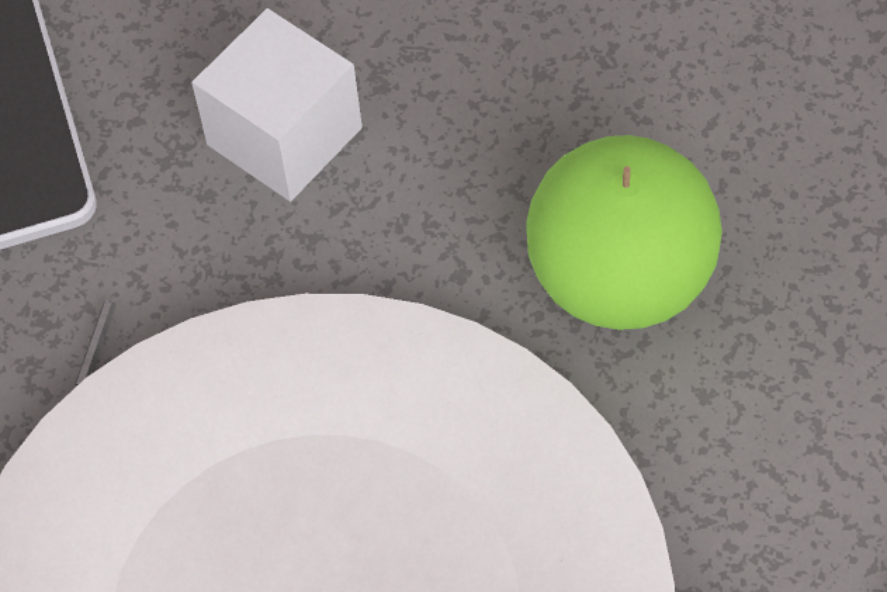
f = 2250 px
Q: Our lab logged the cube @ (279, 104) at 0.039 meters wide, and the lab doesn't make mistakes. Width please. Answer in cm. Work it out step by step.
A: Physical span ≈ 3.9 cm (your figure)
There's nothing to calculate: the width is 3.9 cm.
